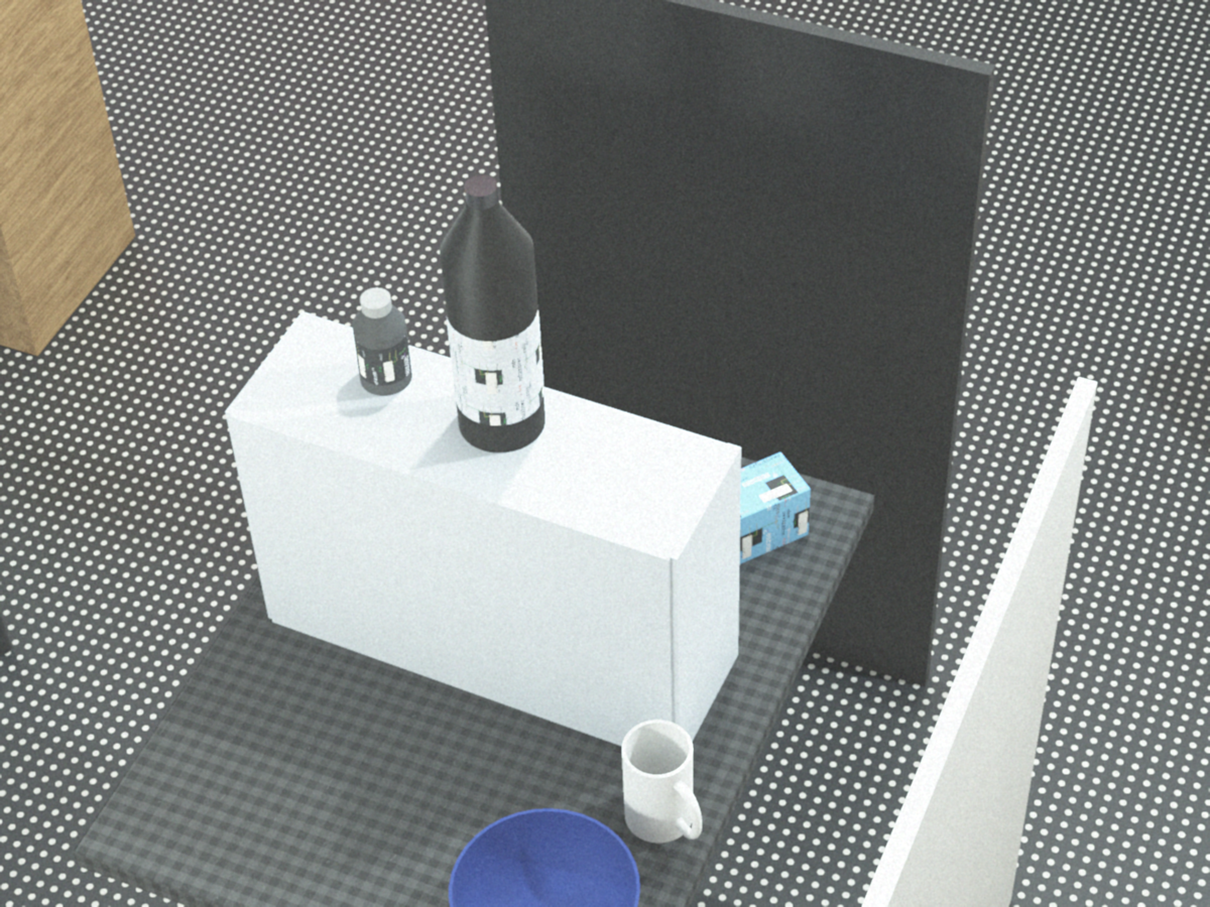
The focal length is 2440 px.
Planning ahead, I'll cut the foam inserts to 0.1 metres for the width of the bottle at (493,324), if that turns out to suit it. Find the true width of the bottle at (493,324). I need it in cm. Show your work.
Depth ~ 230.6 cm
Edges: (447, 318), (537, 309)
Apparent size = sqrt((537 - 447)**2 + (318 - 309)**2) = 90 px
Physical size = depth * apparent size / focal length = 230.6 * 90 / 2440 = 8.5 cm
